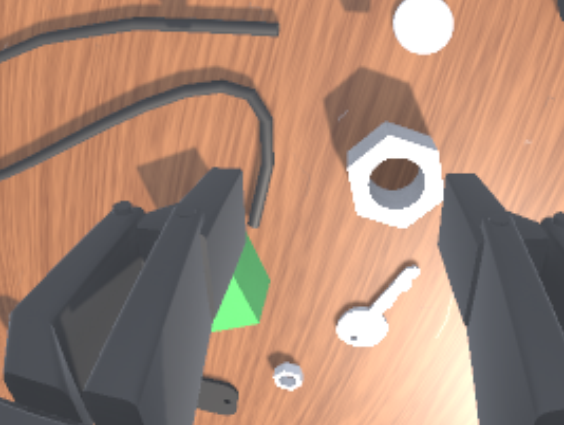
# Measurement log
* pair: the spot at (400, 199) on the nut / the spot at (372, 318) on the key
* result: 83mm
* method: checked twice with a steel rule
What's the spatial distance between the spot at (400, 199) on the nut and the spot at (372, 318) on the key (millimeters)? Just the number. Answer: 83
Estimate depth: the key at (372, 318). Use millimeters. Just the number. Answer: 272
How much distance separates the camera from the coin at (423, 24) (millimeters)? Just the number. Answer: 193
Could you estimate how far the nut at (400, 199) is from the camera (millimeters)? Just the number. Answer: 225
